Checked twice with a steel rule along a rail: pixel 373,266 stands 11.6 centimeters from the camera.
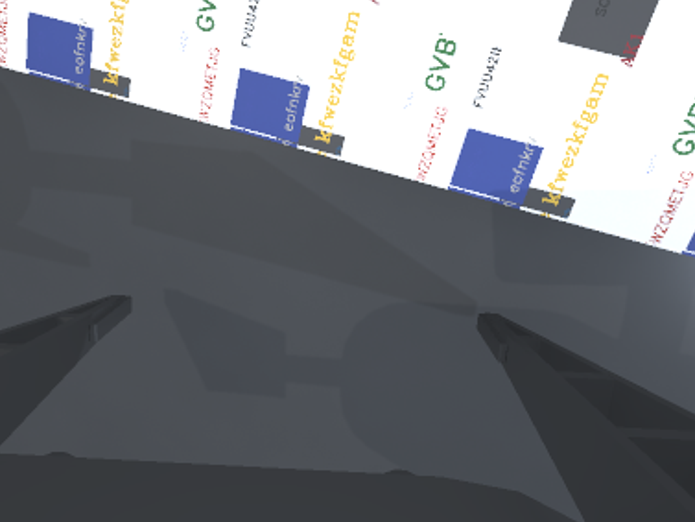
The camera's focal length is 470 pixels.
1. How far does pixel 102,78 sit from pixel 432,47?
7.2 centimeters
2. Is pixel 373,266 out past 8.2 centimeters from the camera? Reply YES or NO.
YES
